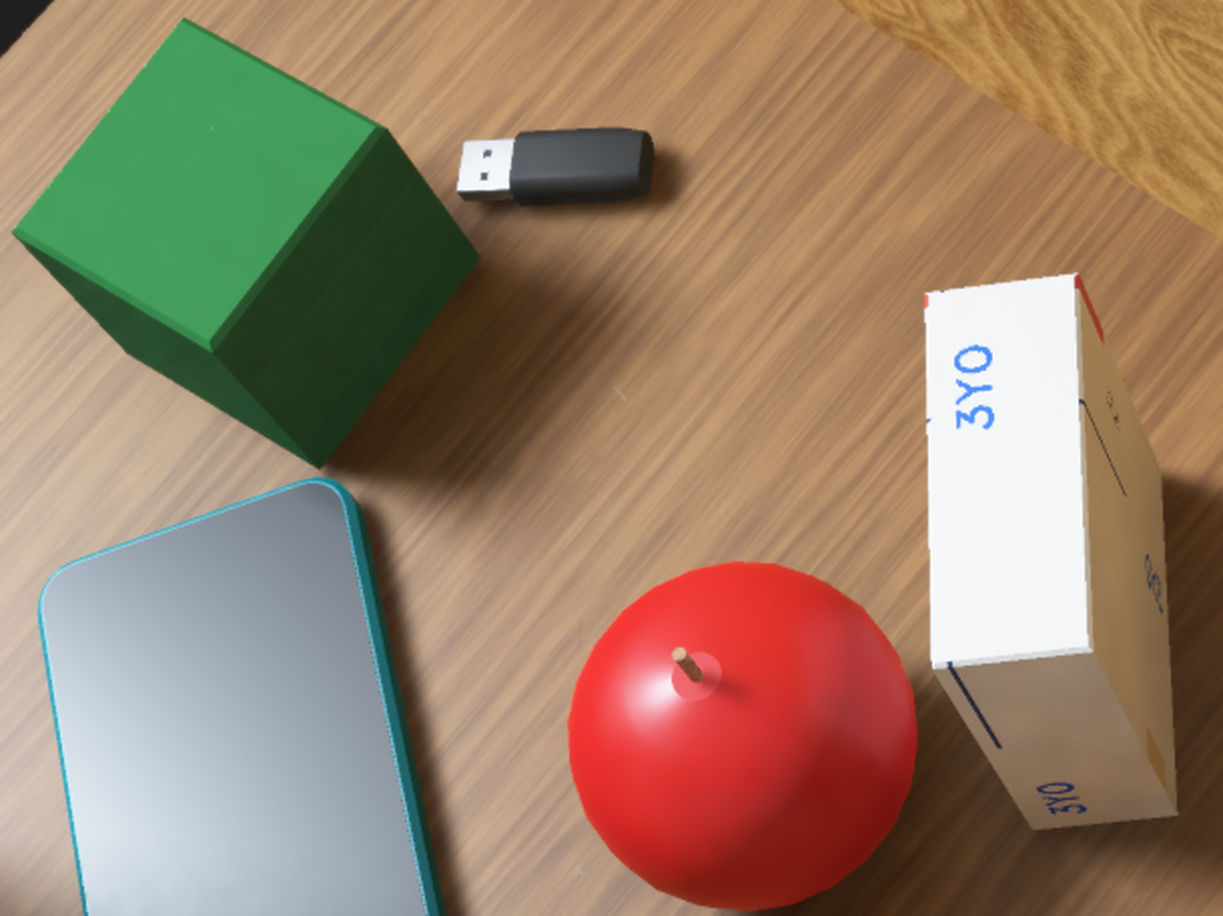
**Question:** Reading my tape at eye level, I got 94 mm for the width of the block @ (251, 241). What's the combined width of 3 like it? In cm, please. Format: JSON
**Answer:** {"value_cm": 28.2}

